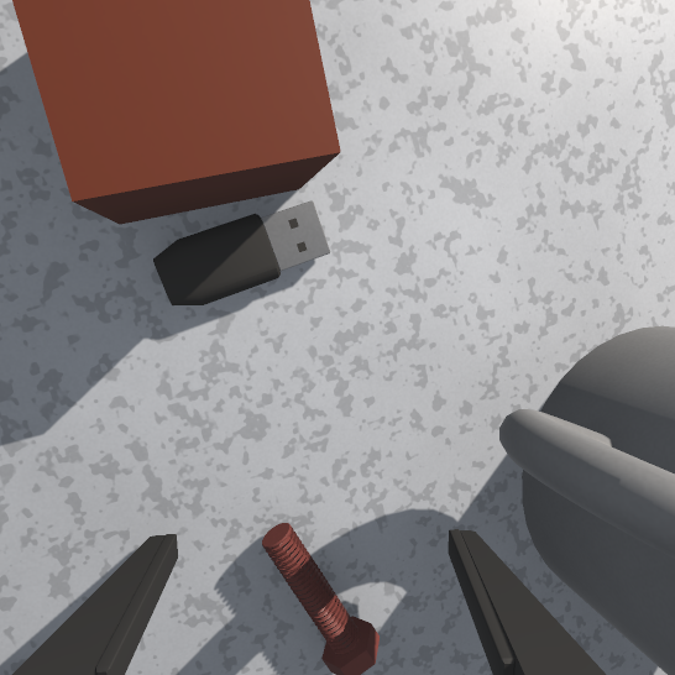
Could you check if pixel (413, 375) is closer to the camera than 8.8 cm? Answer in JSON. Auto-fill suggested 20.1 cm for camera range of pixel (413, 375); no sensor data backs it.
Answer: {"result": false}
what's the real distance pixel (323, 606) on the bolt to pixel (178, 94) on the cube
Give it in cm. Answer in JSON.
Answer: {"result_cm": 11}
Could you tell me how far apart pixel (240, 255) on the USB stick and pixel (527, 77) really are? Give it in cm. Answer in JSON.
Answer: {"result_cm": 8.3}
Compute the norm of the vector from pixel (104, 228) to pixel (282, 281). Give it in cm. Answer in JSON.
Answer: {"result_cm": 3.9}
